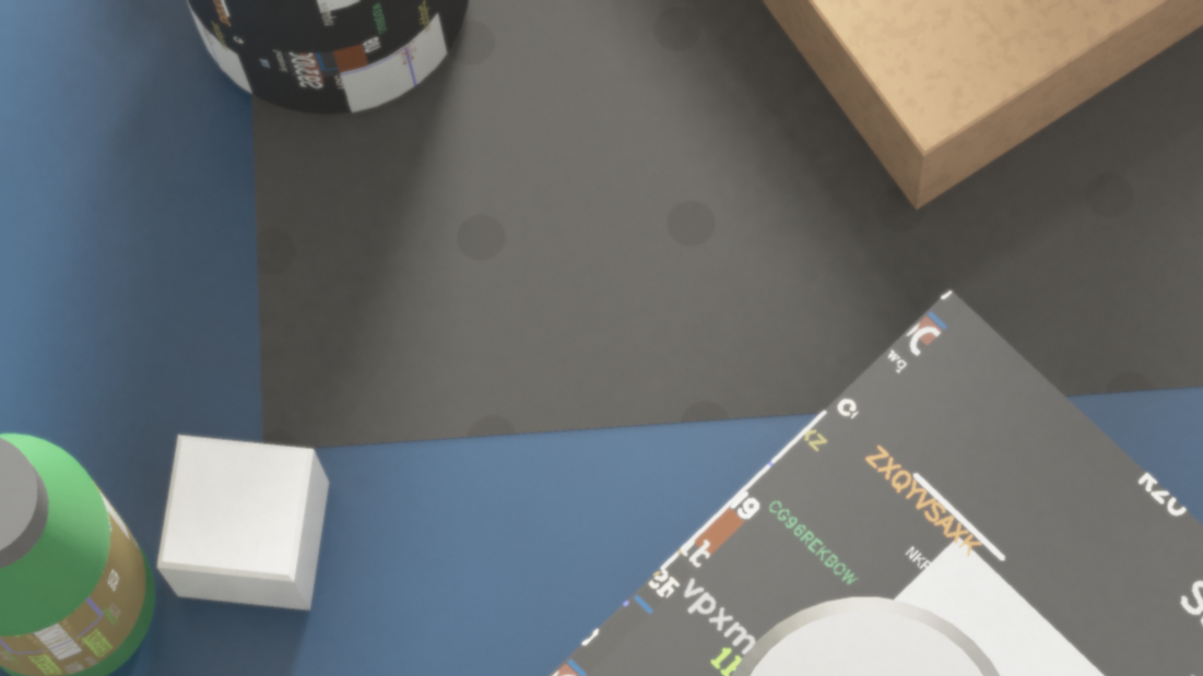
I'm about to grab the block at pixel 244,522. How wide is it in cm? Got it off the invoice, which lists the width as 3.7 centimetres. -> 3.7
